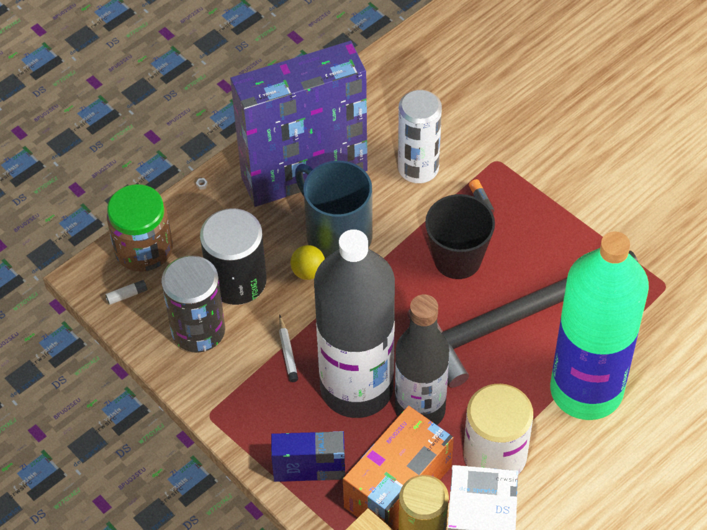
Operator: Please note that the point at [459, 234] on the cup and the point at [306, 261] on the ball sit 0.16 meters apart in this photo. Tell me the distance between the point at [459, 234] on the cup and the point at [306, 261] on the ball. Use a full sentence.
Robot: A string stretched from the point at [459, 234] on the cup to the point at [306, 261] on the ball would measure 0.16 meters.
